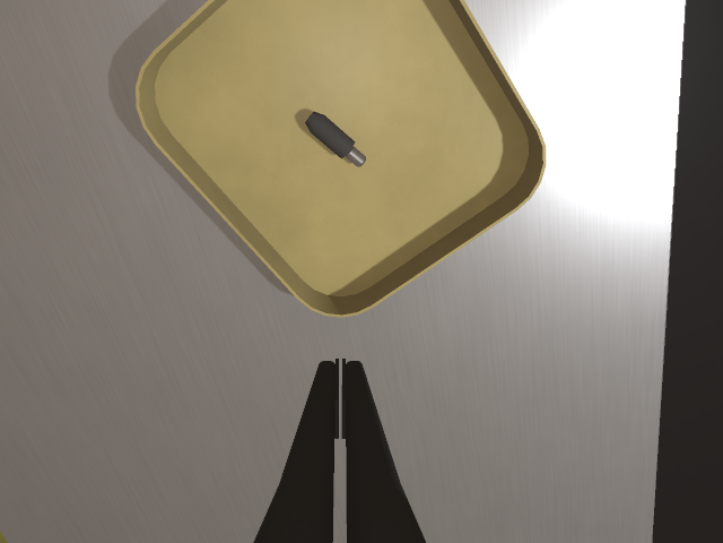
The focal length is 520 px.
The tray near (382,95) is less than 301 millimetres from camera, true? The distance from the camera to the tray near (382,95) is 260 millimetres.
Yes.
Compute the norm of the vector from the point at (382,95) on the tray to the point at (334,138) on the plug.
Roughly 33 millimetres.
